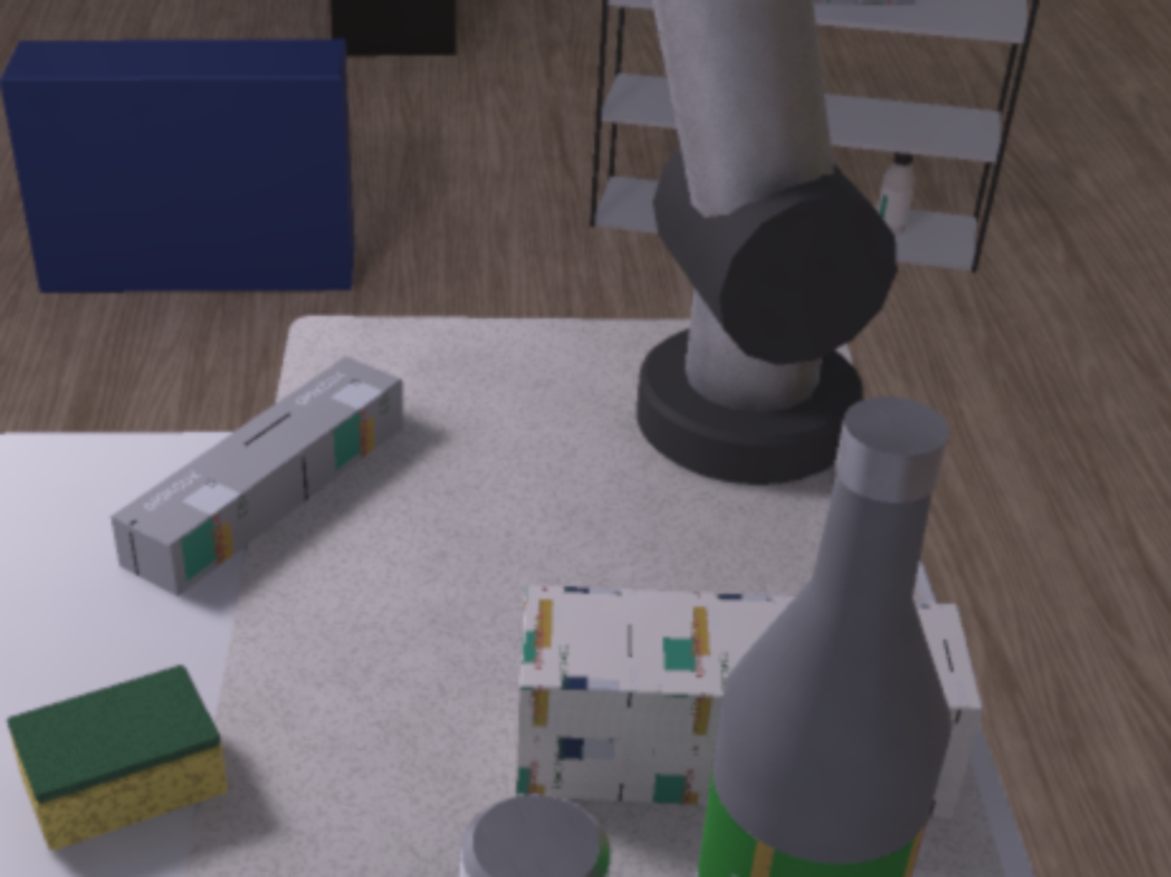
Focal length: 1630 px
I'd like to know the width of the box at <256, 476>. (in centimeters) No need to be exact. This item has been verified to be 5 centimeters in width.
5 centimeters
